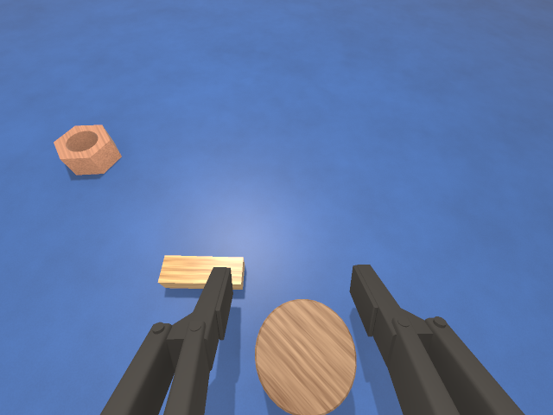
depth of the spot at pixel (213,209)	0.202 meters
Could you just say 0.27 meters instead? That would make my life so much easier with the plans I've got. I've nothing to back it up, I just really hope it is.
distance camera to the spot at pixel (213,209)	0.202 meters
